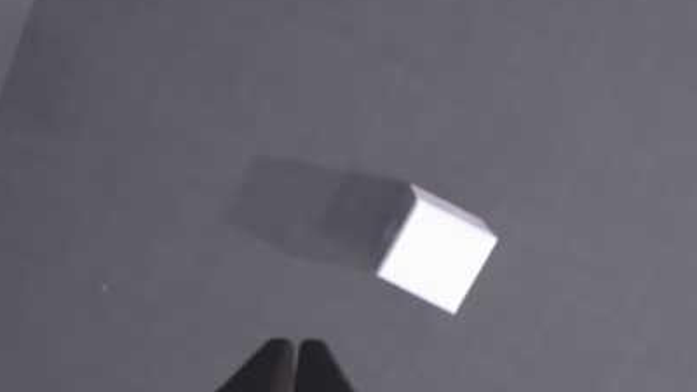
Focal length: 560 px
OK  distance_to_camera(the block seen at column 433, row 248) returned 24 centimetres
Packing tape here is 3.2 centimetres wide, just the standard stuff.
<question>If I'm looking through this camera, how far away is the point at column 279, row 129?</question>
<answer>26.9 centimetres.</answer>
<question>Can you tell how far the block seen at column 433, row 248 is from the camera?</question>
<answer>24 centimetres.</answer>
